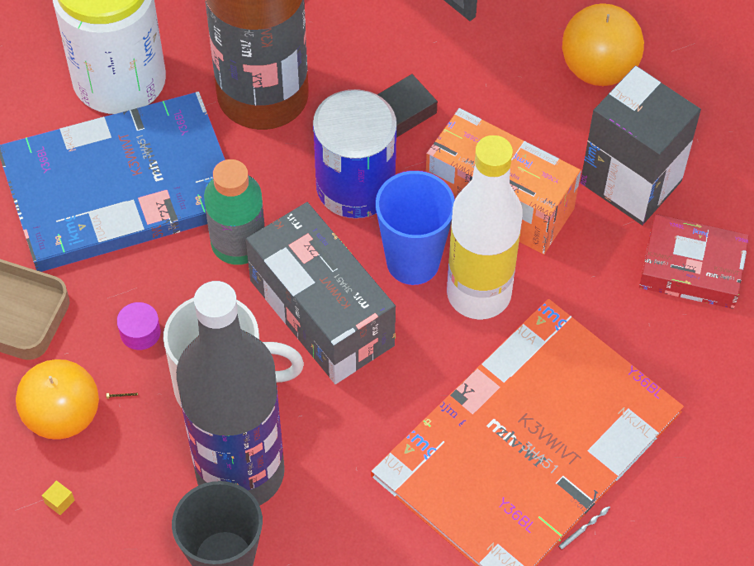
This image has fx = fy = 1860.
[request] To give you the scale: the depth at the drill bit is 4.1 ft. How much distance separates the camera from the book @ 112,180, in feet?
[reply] The depth of the book @ 112,180 is 4.4 ft.
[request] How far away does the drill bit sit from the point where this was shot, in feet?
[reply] Relative to the camera, the drill bit sits at a depth of 4.1 ft.
